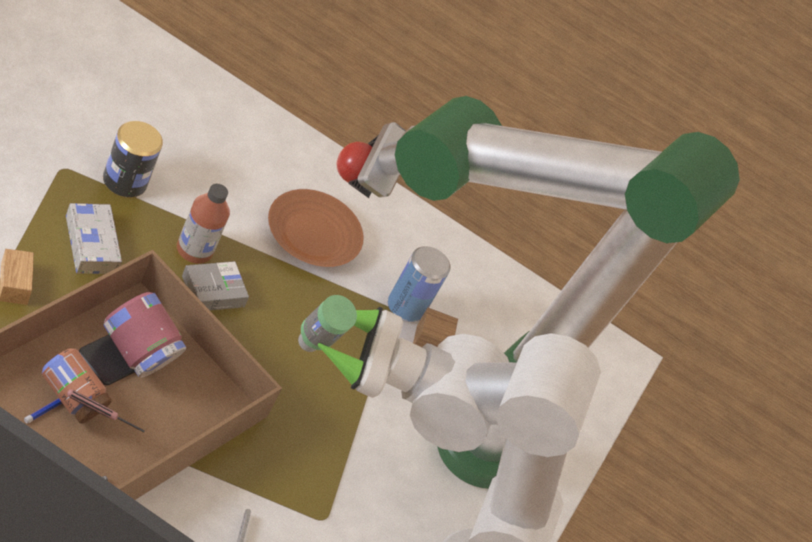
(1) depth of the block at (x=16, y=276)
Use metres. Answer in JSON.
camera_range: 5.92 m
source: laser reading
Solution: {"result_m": 5.92}
